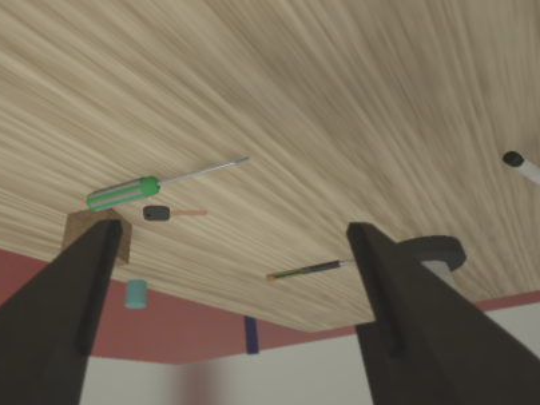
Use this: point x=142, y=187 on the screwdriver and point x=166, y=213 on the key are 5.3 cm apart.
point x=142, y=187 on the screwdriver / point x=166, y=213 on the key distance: 5.3 cm
